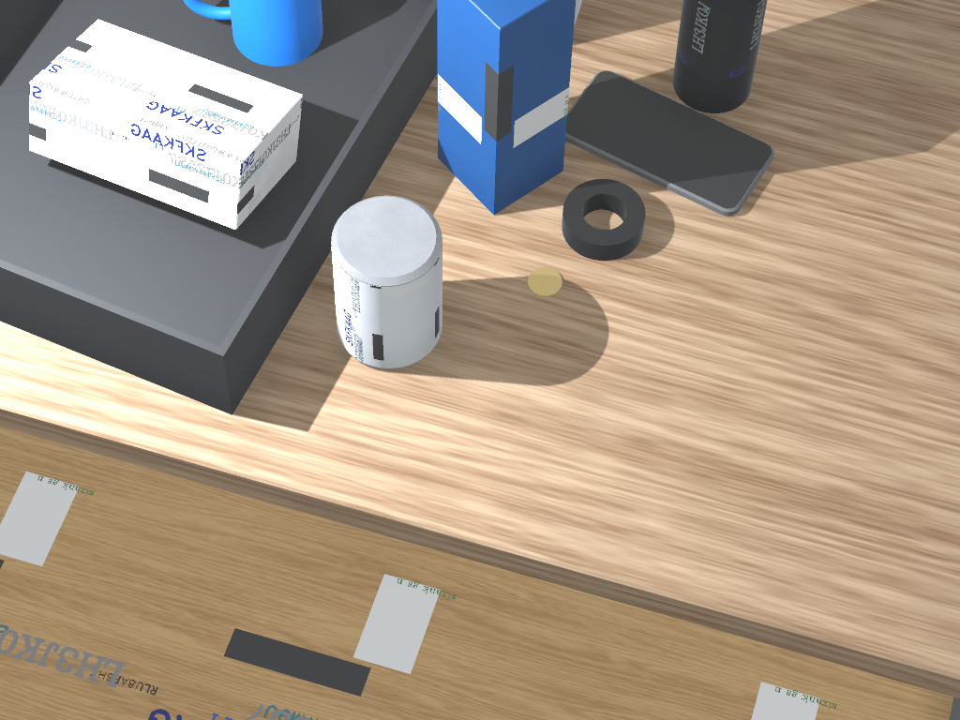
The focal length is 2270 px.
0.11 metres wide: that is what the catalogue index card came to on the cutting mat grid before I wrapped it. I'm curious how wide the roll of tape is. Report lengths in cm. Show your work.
Depth ≈ 163.0 cm
Edge pixels: (562, 219), (644, 219)
Span in pixels = 644 - 562 = 82 px
True span = depth × span in pixels / focal length = 163.0 × 82 / 2270 = 5.9 cm
